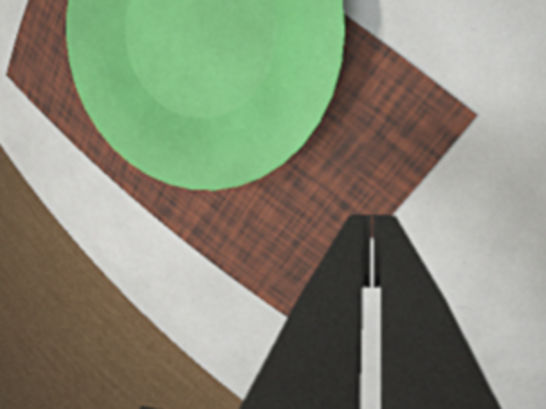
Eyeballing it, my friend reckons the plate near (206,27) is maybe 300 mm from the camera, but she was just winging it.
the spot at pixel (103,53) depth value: 284 mm
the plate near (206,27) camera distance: 257 mm
